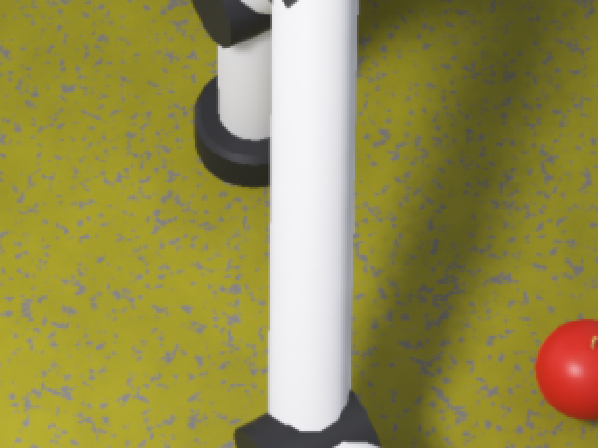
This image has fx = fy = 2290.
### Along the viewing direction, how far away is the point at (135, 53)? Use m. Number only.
1.55

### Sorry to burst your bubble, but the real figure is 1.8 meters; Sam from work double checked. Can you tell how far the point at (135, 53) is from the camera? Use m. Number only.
1.8

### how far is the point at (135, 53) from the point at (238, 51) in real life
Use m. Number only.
0.2

